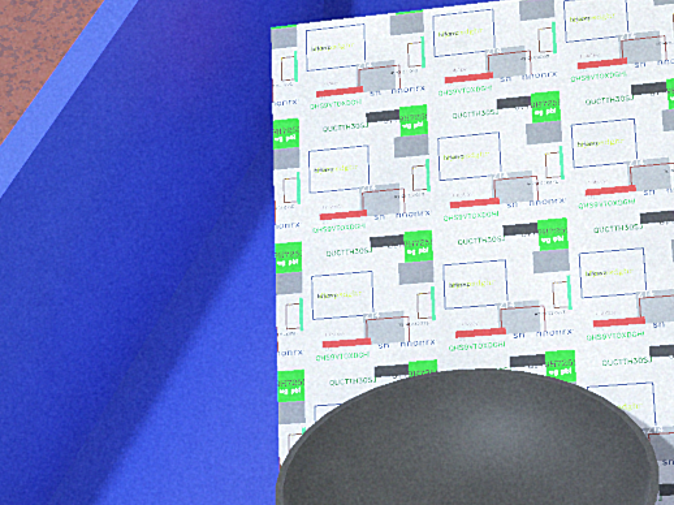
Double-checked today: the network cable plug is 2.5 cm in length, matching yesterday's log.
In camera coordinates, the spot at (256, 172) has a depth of 99.8 cm.
